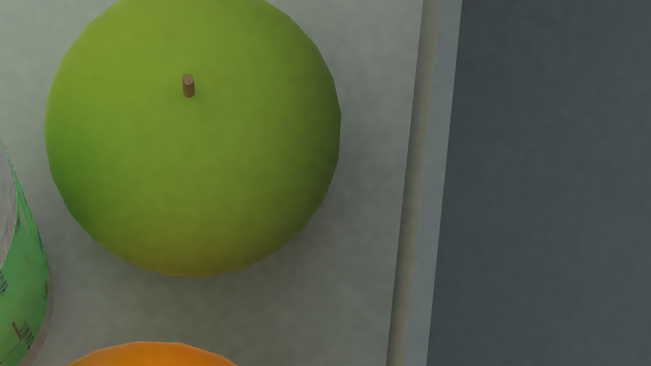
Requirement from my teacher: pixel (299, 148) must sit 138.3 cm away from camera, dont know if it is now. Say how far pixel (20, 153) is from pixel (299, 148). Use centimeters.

That's roughly 8.5 cm.

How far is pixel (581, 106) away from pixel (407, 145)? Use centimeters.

About 4.3 cm.

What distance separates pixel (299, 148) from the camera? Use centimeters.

The camera is 56.2 cm from pixel (299, 148).

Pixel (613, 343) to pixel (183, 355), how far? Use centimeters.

roughly 11.1 cm

